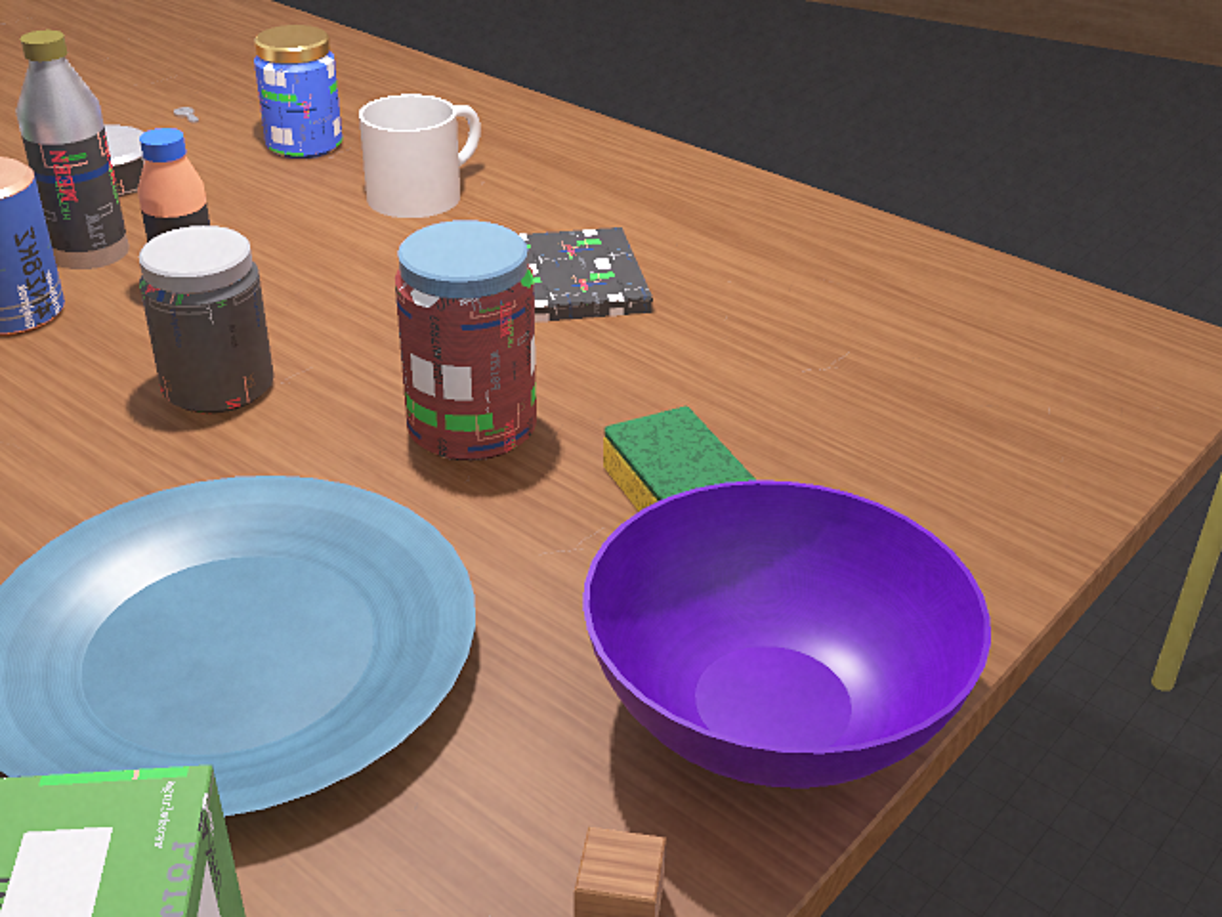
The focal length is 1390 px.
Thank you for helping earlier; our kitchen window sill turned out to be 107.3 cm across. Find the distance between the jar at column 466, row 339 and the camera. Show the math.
Physical size ~ 14.9 cm
Edges: (463, 220), (468, 459)
Size in pixels = sqrt((468 - 463)**2 + (459 - 220)**2) = 239 px
Distance = focal length * physical size / size in pixels = 1390 * 14.9 / 239 = 86.7 cm
